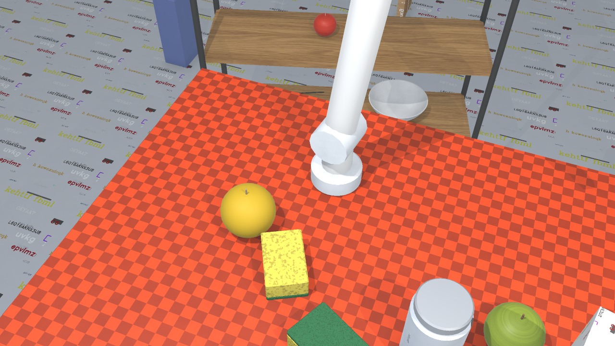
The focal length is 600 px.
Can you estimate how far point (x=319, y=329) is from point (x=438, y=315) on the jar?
16.4 cm
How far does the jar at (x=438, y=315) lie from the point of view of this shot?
66.3 cm
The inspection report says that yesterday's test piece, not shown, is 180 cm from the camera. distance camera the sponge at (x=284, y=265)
82.1 cm
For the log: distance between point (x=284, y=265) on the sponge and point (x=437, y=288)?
22.5 cm
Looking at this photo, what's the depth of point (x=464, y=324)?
65.7 cm
